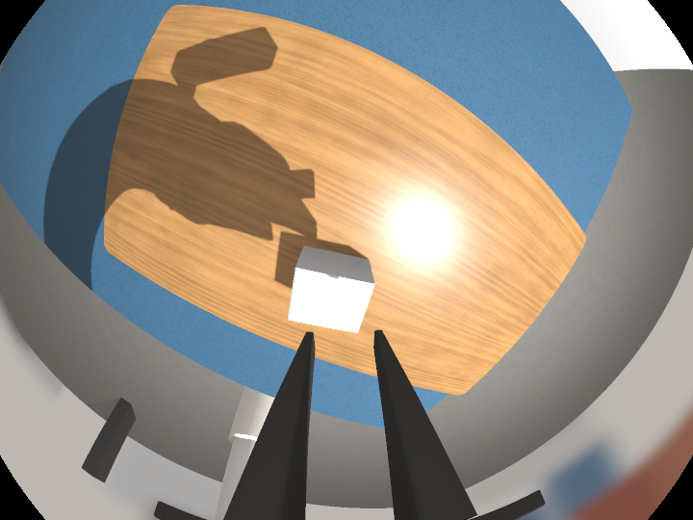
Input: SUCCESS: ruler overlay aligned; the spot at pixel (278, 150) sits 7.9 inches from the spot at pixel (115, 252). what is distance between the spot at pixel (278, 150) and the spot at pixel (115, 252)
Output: 7.9 inches
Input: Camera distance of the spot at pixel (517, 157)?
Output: roughly 5.8 inches
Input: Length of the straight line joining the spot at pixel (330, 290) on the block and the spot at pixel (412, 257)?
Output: roughly 2.8 inches
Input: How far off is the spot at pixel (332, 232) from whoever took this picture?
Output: roughly 6.7 inches
